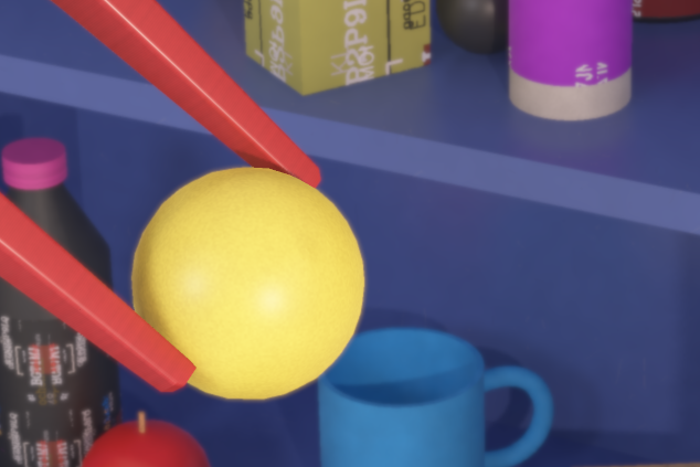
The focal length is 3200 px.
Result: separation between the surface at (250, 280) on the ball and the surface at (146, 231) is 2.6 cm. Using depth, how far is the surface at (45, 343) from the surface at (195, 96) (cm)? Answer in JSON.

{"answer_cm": 92.7}

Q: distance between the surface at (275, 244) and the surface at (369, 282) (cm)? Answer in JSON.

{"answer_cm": 104.9}

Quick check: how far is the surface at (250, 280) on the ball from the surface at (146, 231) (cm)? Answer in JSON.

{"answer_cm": 2.6}

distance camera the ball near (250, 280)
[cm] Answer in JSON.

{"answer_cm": 55.1}

